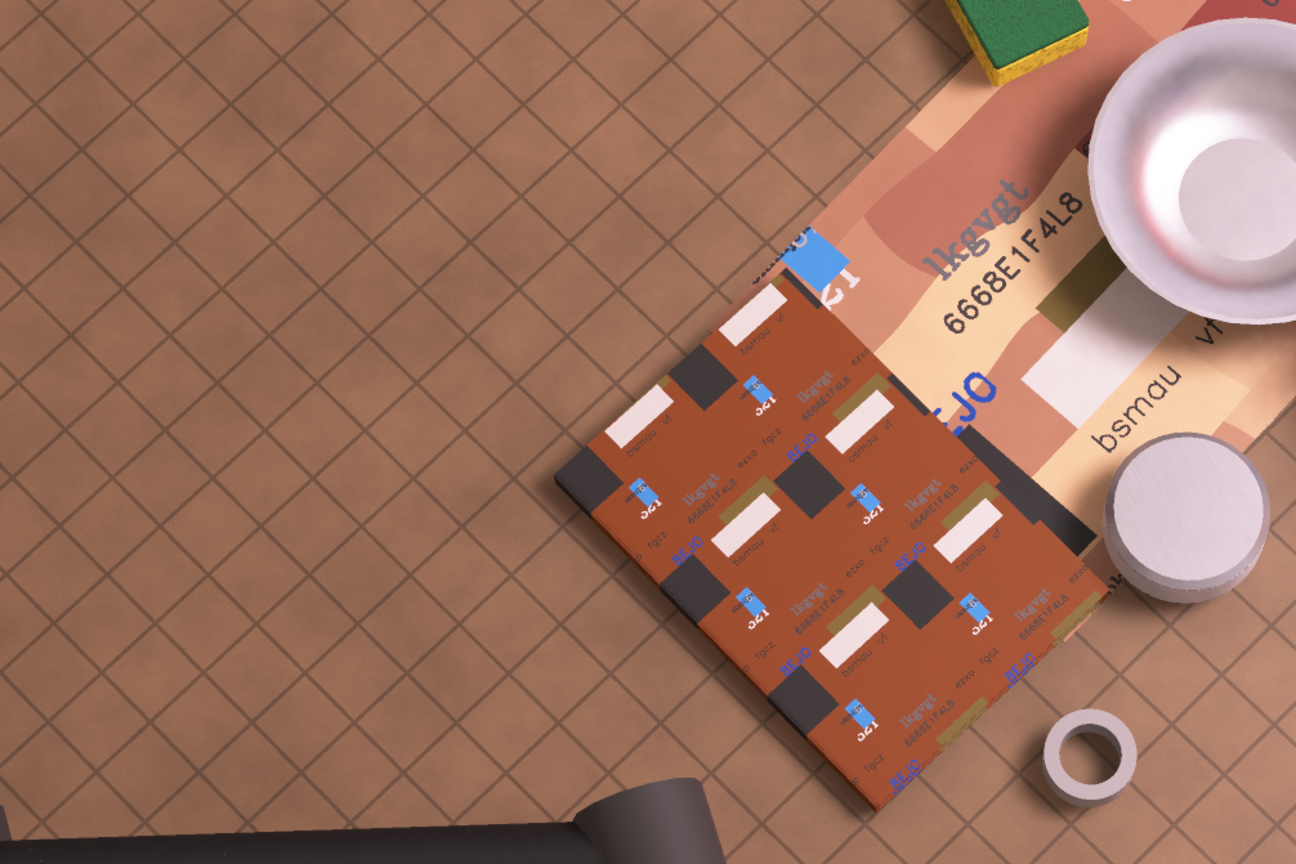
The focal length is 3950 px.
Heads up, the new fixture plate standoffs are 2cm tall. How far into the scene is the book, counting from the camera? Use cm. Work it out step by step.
Real size ≈ 16.8 cm
Edges: (716, 647), (944, 425)
Apparent size = √((944 - 716)² + (647 - 425)²) = 318 px
Depth = focal length × real size / apparent size = 3950 × 16.8 / 318 = 208.7 cm
